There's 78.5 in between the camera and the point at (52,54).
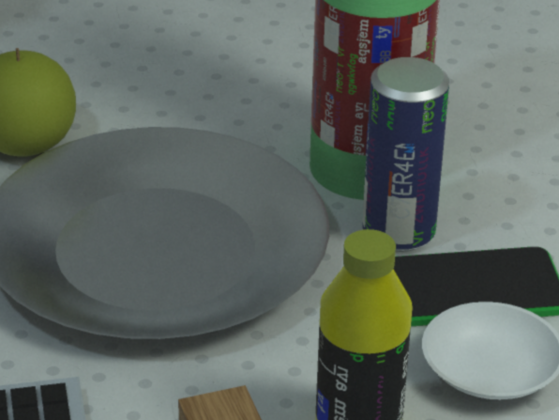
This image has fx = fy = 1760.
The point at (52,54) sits 78.5 in from the camera.
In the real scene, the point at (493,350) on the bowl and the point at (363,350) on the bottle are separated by 8.7 in, point to point.
